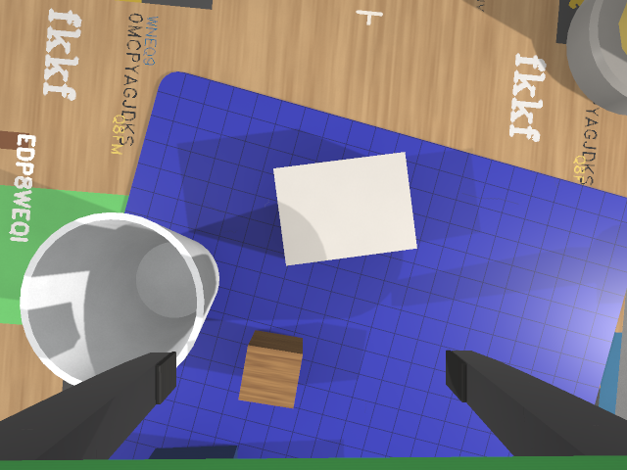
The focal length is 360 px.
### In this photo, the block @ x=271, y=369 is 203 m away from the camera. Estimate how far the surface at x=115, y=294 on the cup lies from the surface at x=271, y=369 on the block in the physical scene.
roughly 99 mm

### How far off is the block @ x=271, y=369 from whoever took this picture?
It looks closer to 203 mm, so I'd double-check that 203 m.

